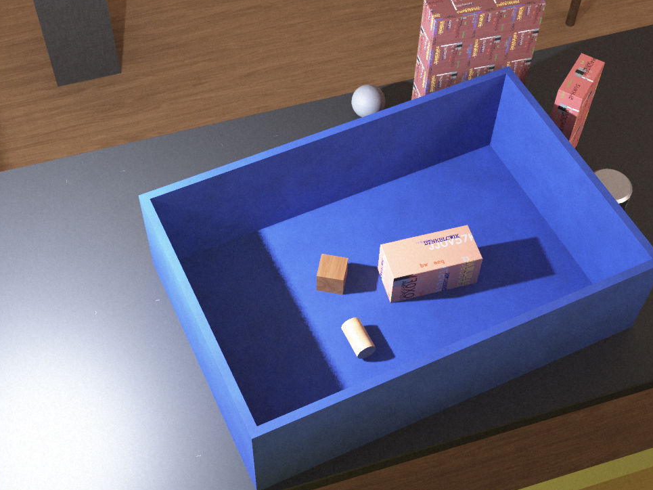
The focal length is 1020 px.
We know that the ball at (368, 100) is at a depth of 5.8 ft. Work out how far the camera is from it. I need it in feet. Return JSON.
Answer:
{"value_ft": 5.8}
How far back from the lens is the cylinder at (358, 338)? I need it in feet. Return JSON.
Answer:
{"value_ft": 5}
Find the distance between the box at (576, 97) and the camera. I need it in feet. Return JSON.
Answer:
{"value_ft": 5.2}
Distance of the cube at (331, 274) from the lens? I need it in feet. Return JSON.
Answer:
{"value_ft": 5.2}
